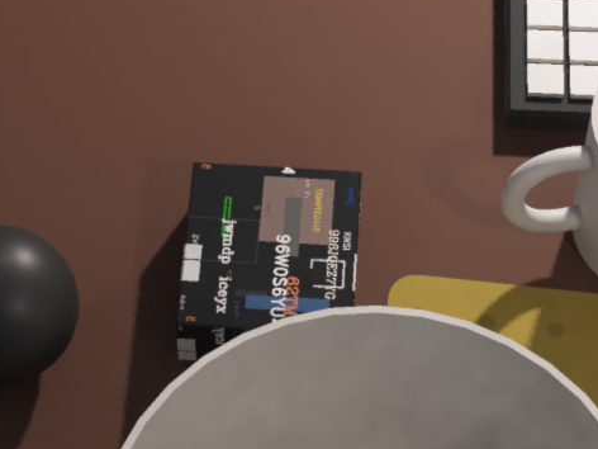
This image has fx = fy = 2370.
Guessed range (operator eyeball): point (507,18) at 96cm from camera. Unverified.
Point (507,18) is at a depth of 109cm.
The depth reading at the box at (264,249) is 100.1cm.
